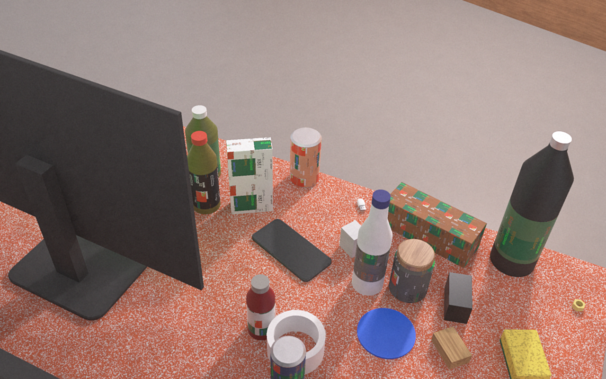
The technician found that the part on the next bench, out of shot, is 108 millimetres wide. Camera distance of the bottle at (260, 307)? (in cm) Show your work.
True span ~ 4.6 cm
Edges: (246, 307), (274, 307)
Span in the image = 274 - 246 = 28 px
Focal length ~ 620 px
Depth = focal length * true span / span in the image = 620 * 4.6 / 28 = 101.9 cm
